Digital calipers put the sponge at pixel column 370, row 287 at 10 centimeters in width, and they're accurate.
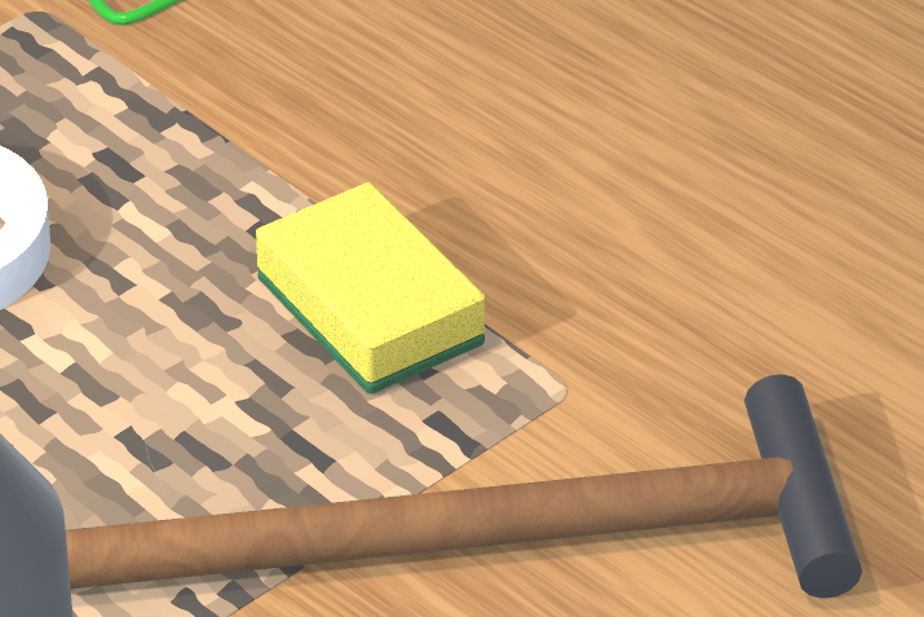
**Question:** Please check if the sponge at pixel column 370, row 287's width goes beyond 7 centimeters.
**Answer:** yep

